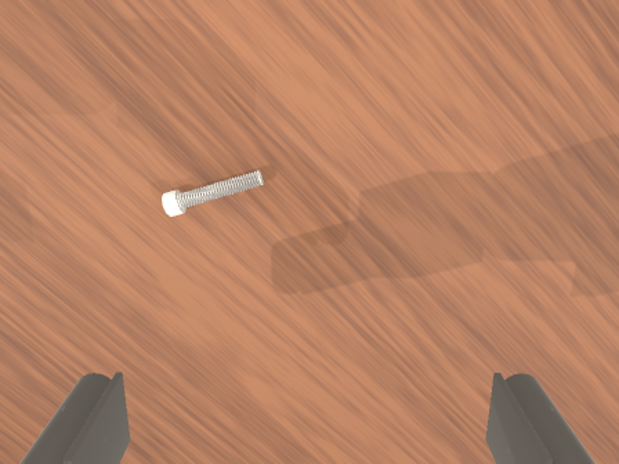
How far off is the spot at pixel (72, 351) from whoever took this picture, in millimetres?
228 mm.
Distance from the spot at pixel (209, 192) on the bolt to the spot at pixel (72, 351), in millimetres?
98 mm.
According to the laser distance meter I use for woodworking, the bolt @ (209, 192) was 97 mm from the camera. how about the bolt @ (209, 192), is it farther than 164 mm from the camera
No.
